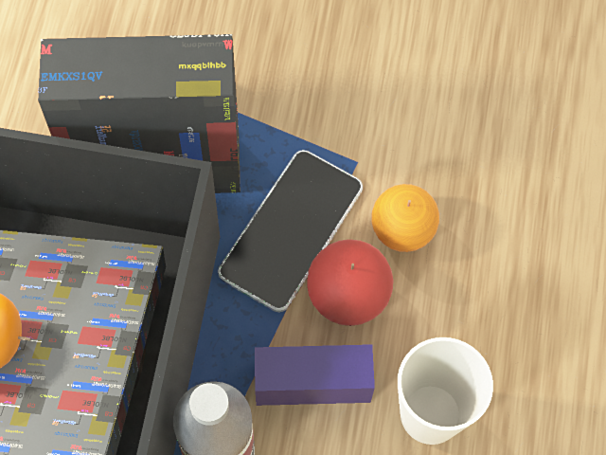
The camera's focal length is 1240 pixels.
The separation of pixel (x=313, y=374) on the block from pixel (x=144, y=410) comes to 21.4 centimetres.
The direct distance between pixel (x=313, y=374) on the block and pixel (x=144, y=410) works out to 21.4 centimetres.
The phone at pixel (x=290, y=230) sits 157.2 centimetres from the camera.
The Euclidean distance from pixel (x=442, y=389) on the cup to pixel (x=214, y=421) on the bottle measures 36.7 centimetres.
